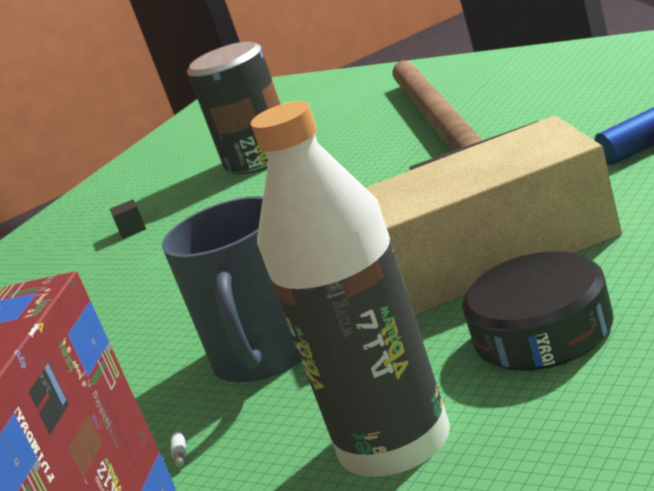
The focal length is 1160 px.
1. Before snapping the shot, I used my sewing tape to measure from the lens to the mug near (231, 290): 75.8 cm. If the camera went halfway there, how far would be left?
It works out to 37.9 cm.
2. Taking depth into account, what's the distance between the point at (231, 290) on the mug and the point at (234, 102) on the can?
I get 44.1 cm.
